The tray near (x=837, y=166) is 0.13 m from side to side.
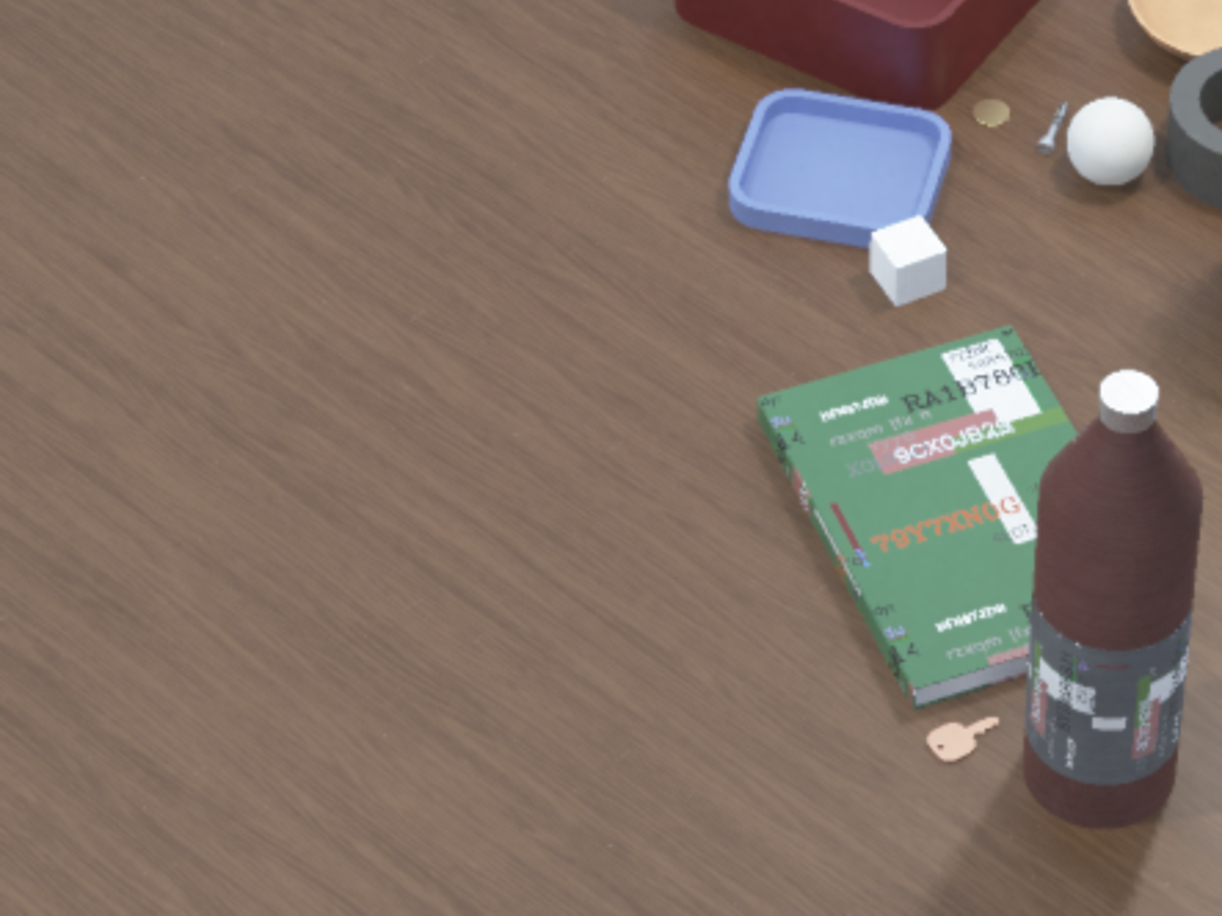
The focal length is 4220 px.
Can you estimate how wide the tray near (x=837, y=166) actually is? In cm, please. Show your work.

Real size = 13.0 cm (your figure)
So the width is 13.0 cm.
